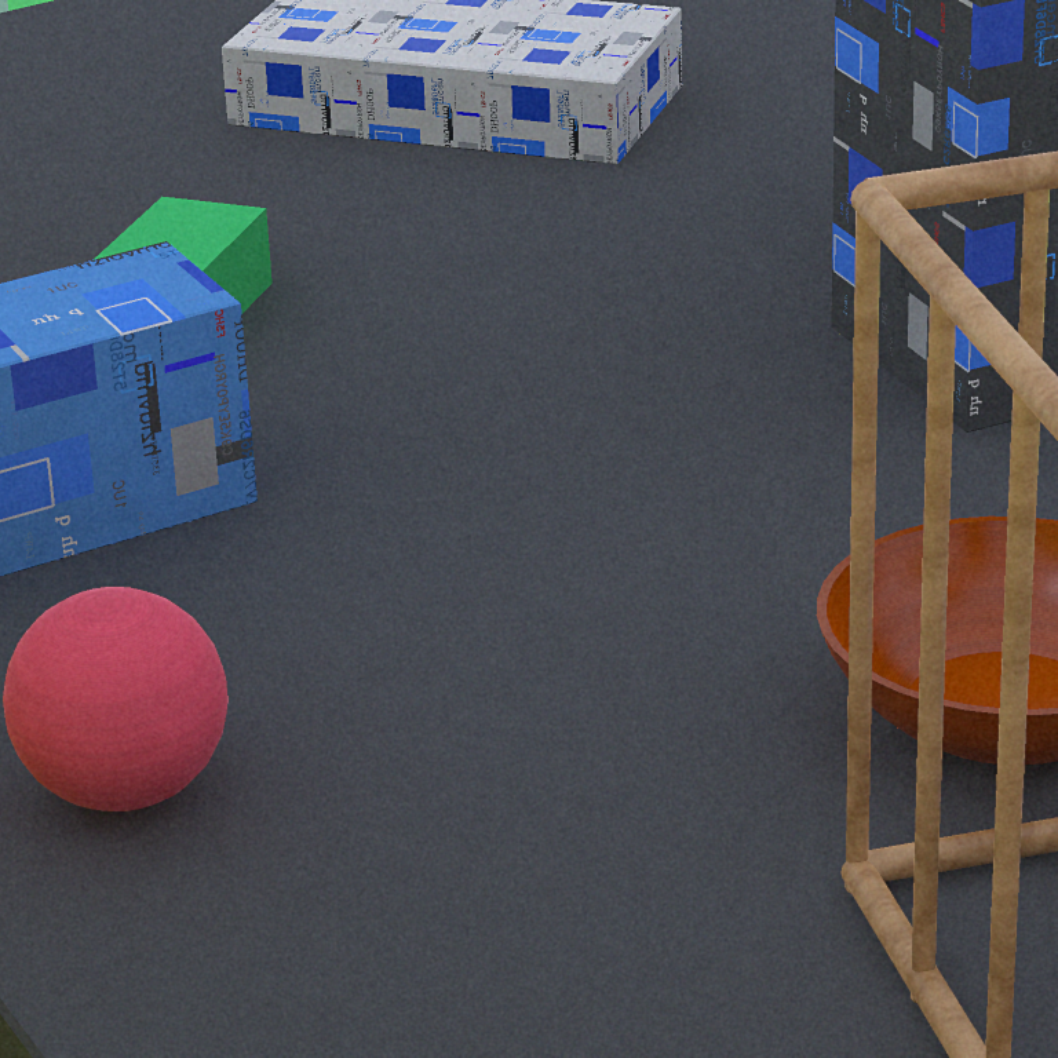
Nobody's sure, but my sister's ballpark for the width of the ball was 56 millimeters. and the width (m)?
Approx. 0.065 metres

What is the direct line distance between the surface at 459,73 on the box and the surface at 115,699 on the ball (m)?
Approx. 0.527 metres

